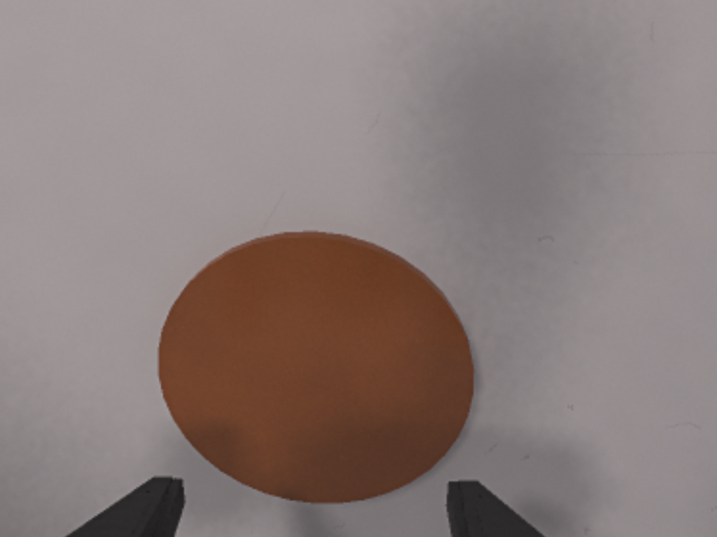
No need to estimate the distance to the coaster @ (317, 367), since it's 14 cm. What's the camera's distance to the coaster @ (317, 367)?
It's 14 cm away.
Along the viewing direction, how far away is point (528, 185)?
Depth: 12.4 cm.
